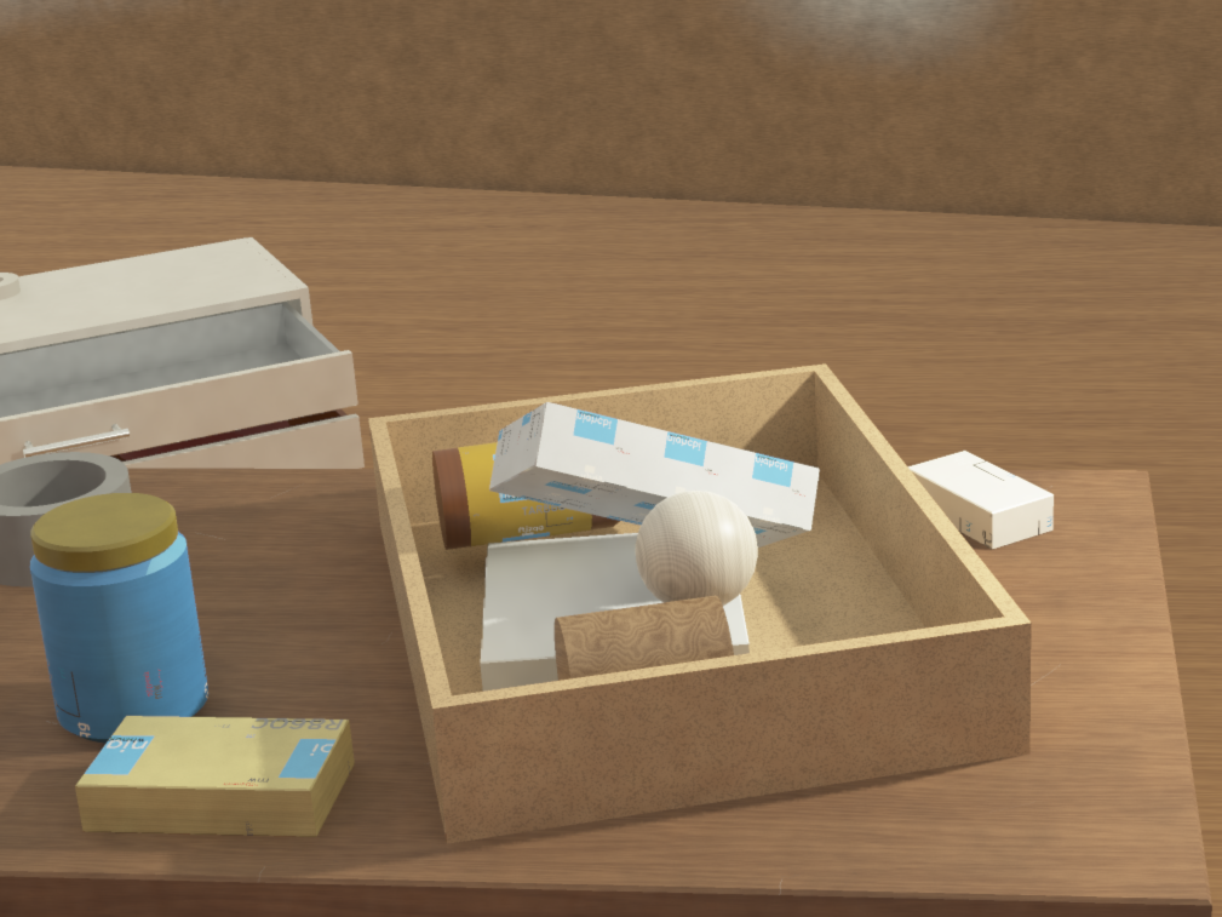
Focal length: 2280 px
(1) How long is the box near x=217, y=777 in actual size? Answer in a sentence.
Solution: It comes to about 129 mm.
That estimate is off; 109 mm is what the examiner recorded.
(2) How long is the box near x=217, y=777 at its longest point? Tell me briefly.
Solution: 109 mm end to end.
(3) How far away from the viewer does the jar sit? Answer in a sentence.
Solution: That's 1002 mm.
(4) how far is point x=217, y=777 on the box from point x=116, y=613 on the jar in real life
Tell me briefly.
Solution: 99 mm
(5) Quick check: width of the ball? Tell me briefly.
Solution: 54 mm wide.
